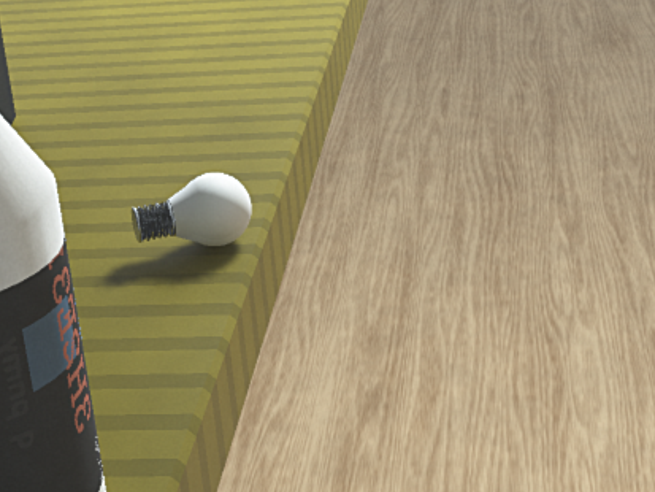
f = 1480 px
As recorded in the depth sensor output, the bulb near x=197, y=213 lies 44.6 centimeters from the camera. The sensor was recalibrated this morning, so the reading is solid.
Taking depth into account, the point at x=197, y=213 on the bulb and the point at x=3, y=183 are 17.3 centimeters apart.
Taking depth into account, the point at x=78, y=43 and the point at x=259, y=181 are 21.7 centimeters apart.
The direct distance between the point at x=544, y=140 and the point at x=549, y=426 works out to 96.5 centimeters.
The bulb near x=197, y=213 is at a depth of 44.6 centimeters.
